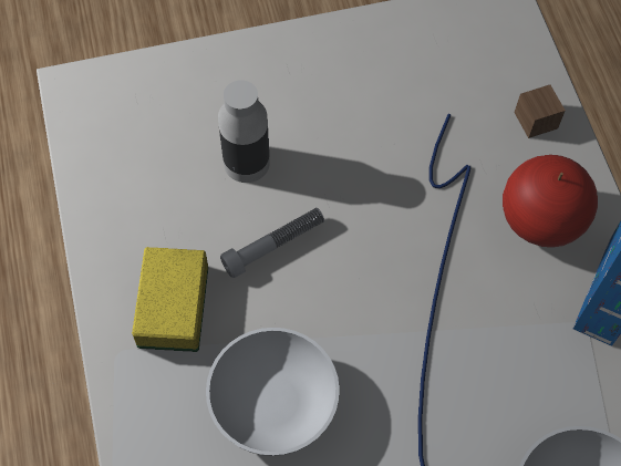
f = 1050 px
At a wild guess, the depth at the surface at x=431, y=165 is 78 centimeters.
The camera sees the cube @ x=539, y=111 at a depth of 100.4 centimeters.
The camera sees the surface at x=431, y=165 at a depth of 100.9 centimeters.
